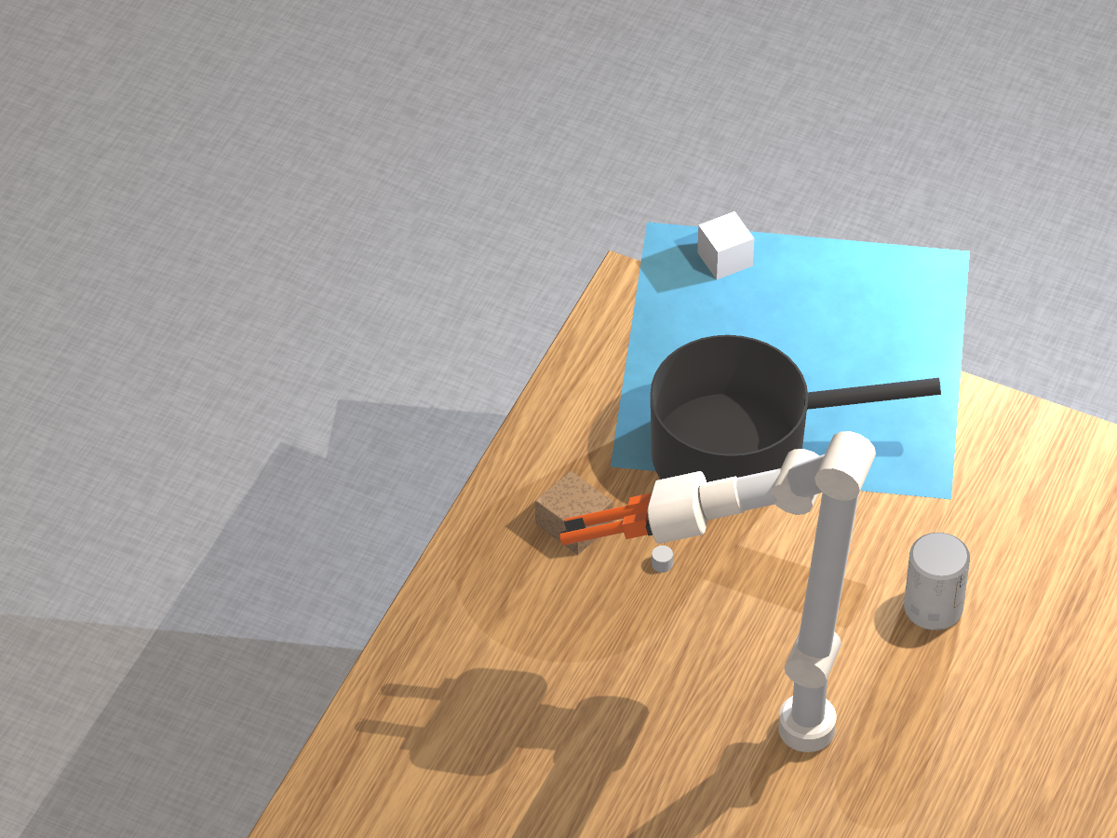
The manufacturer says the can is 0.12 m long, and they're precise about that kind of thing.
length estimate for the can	0.12 m.
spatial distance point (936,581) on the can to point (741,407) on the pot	0.42 m.
